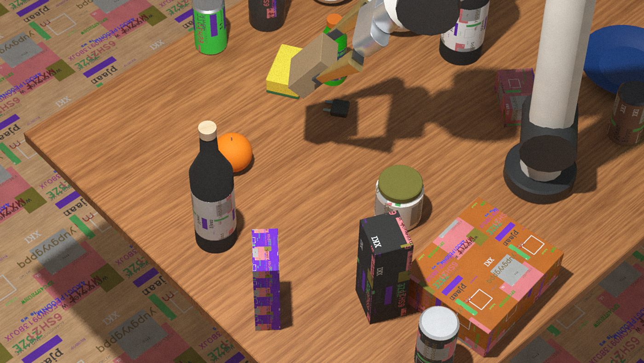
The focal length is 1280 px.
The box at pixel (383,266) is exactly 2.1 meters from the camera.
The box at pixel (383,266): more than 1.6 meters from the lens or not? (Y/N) Y
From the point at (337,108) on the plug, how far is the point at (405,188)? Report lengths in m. 0.3
